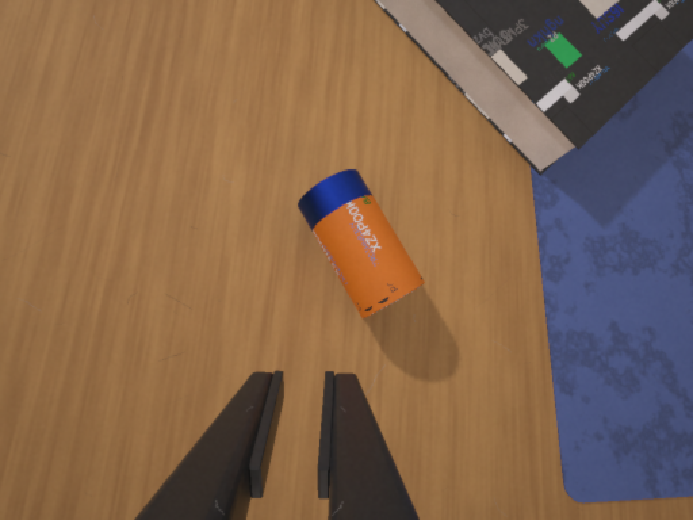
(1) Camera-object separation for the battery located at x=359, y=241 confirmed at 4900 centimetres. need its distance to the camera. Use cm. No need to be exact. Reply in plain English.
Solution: I think there's been a mix-up: it looks like 18 centimetres, not 4900 centimetres.
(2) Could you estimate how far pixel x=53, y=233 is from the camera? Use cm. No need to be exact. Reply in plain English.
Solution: Estimated at 19 centimetres.
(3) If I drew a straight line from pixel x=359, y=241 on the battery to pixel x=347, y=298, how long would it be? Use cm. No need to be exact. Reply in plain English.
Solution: roughly 4 centimetres
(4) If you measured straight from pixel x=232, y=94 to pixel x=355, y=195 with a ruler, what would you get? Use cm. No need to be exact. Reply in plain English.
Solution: roughly 9 centimetres
